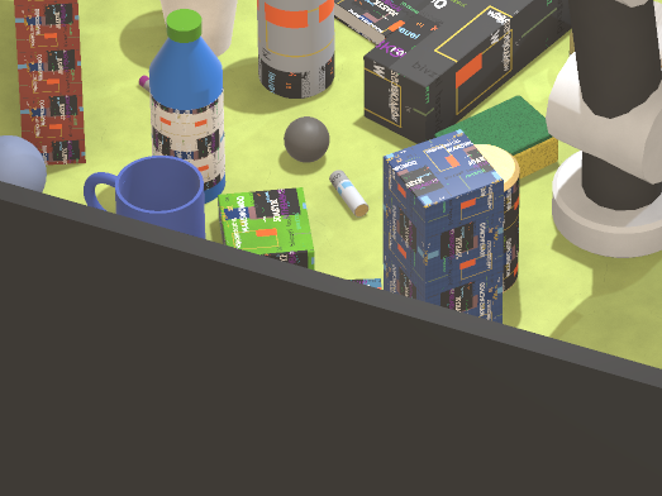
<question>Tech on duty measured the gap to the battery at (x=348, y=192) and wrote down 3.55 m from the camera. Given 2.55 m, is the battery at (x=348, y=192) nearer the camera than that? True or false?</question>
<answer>false</answer>
